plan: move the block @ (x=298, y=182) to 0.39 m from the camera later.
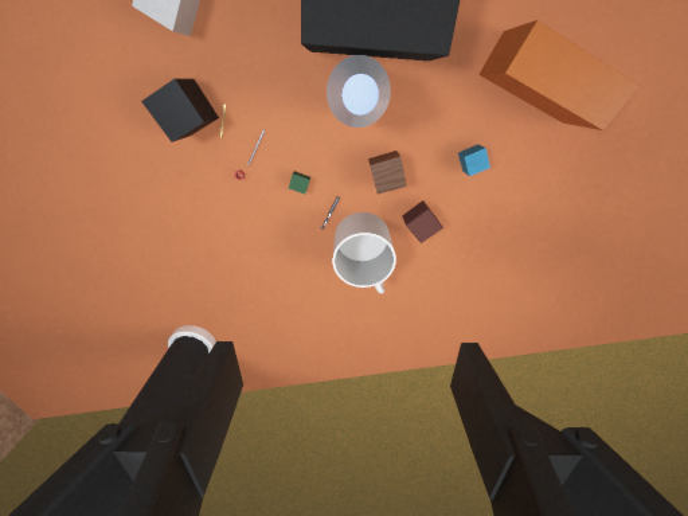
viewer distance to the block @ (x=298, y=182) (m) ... 0.448
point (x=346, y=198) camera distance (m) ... 0.477
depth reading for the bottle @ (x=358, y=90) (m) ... 0.252
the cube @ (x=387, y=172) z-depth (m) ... 0.415
